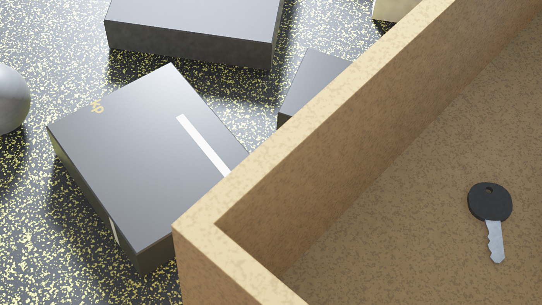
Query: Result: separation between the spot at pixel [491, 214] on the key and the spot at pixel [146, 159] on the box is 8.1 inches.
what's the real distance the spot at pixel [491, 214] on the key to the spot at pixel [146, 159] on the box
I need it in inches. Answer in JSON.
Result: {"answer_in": 8.1}
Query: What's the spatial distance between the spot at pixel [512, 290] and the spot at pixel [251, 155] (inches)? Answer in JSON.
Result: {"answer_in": 7.9}
